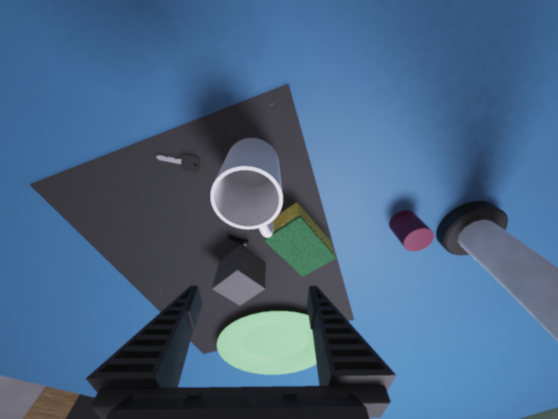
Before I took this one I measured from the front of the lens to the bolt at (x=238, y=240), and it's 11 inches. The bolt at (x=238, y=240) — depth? 11 inches.
